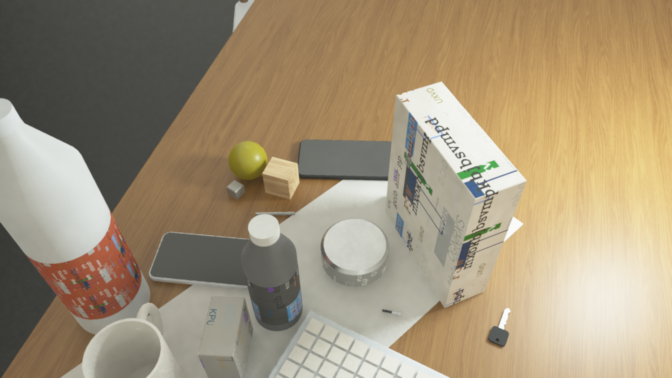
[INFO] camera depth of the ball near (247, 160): 77 cm
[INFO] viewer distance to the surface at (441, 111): 60 cm
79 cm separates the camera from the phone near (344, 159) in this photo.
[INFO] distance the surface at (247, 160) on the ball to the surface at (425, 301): 29 cm
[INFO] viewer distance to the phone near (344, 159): 79 cm
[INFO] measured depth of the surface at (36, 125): 211 cm
